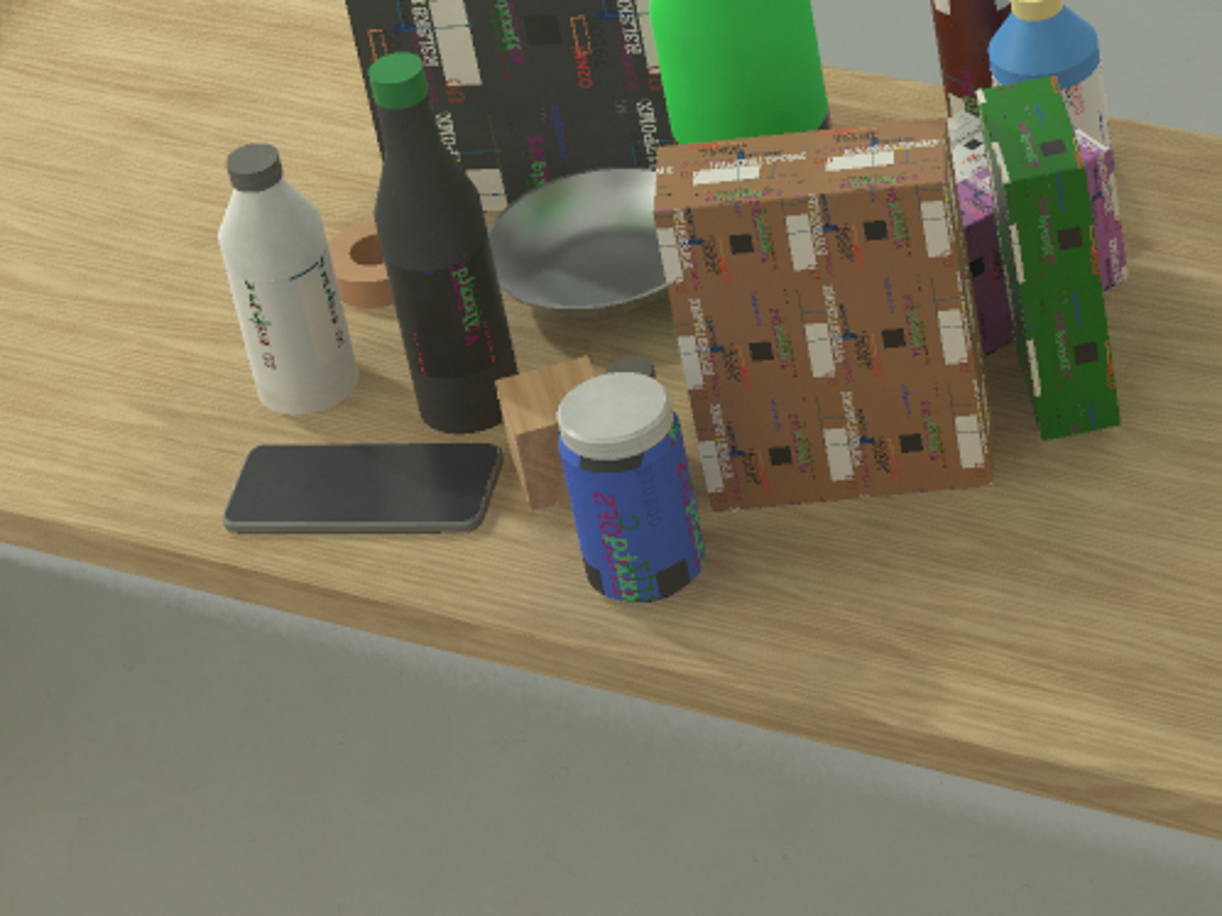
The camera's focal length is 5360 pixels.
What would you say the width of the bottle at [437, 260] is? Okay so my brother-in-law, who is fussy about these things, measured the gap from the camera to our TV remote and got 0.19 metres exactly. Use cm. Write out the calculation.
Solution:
Depth ≈ 297.2 cm
Opposite edges: (382, 254), (485, 231)
Size in the image = √((485 − 382)² + (254 − 231)²) = 106 px
Physical size = depth × size in the image ÷ focal length = 297.2 × 106 ÷ 5360 = 5.9 cm
